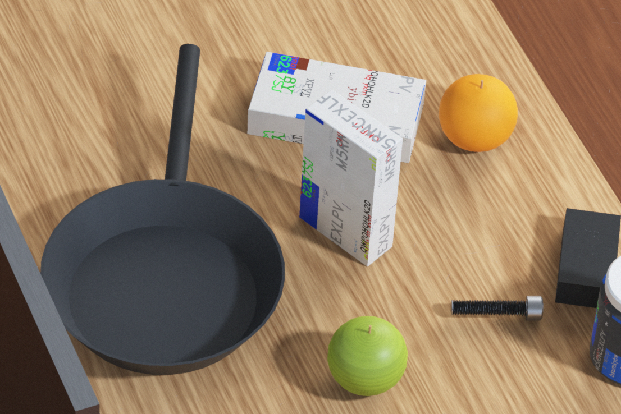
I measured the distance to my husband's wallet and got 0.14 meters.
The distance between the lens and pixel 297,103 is 3 meters.
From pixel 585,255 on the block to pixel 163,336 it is 0.4 meters.
